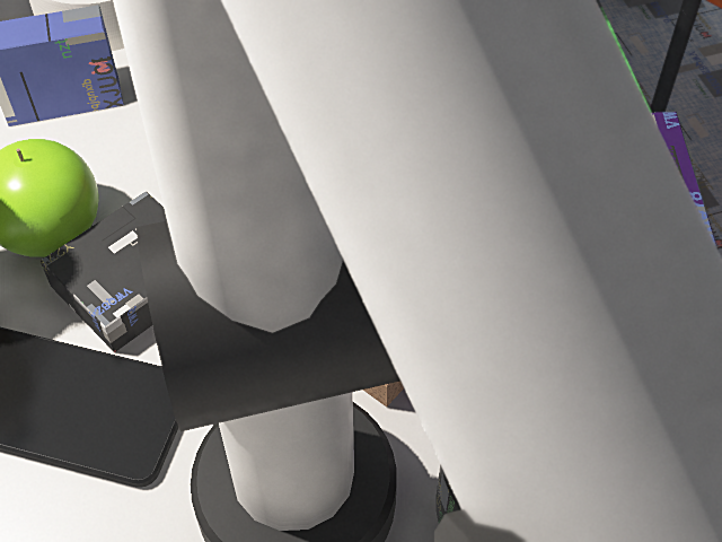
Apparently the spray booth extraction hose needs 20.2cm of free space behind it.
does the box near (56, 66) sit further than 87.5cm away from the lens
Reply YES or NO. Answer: NO.
